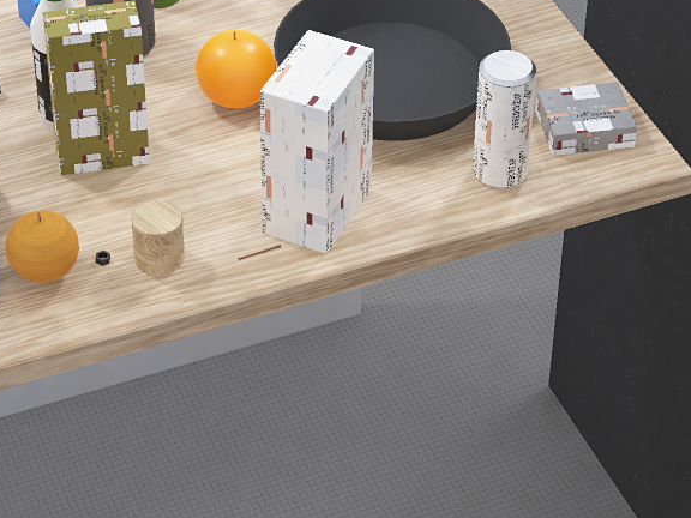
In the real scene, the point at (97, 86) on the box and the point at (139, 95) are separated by 4 cm, point to point.
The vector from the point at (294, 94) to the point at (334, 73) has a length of 5 cm.
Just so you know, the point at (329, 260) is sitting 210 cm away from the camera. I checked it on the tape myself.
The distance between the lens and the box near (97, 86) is 212 cm.
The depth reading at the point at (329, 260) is 210 cm.
